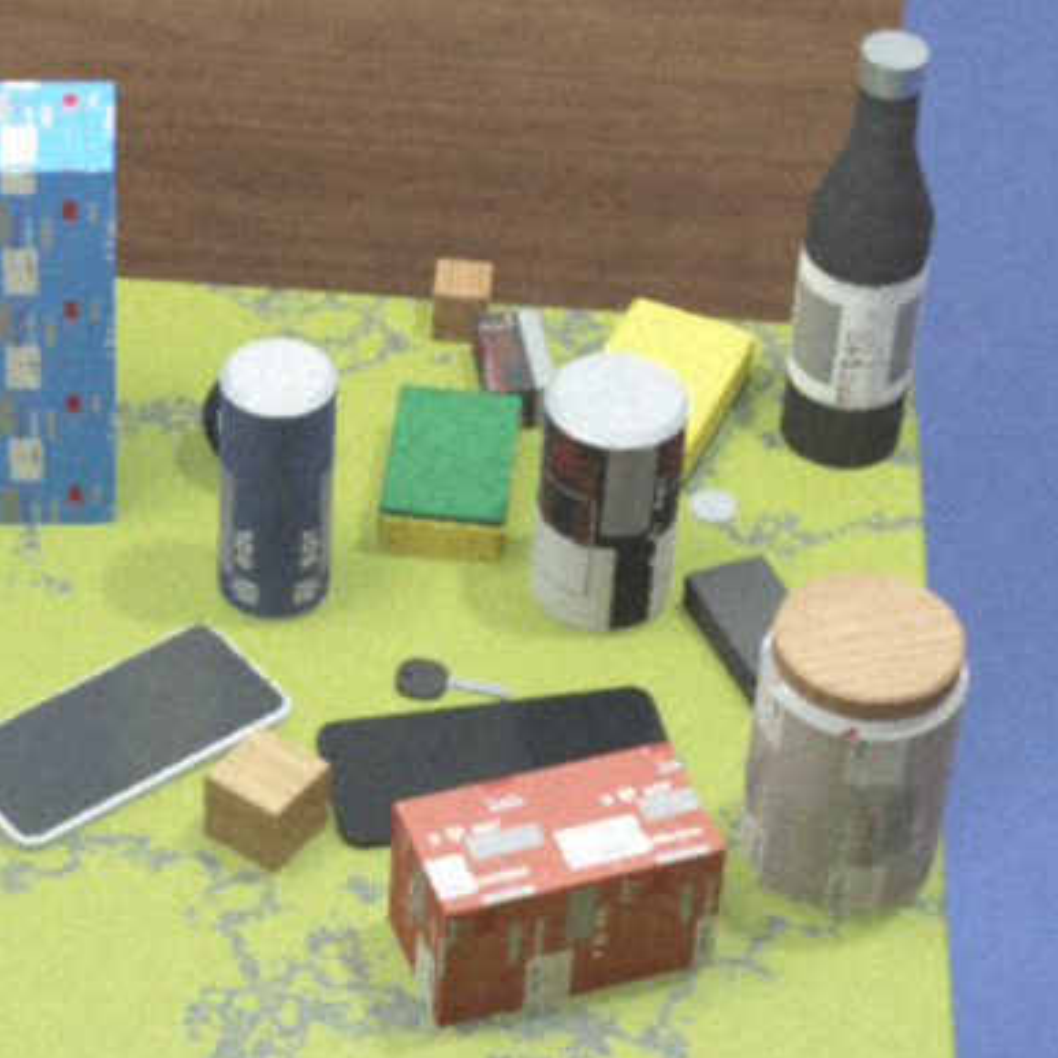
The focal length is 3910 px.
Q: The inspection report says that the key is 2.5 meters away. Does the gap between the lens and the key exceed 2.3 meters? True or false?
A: True
